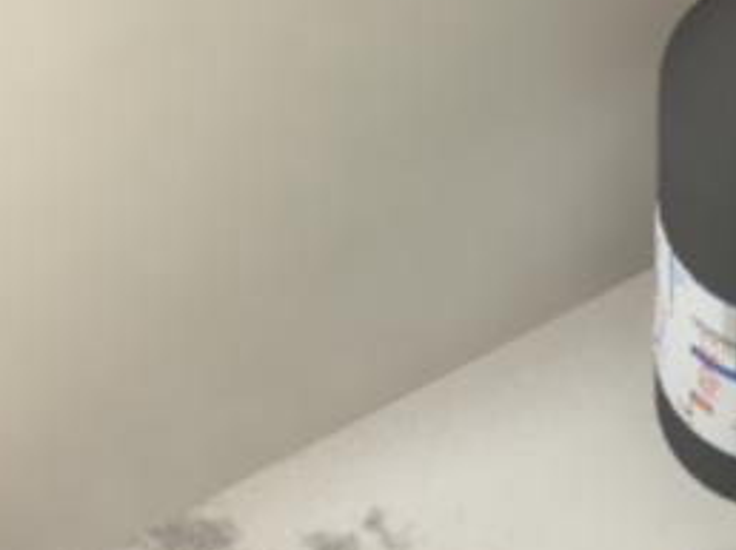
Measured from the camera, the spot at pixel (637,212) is 2.32m away.
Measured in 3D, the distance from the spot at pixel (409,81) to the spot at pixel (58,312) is 0.13m.
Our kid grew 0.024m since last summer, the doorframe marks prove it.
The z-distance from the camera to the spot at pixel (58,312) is 2.16m.
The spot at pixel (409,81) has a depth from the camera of 2.15m.
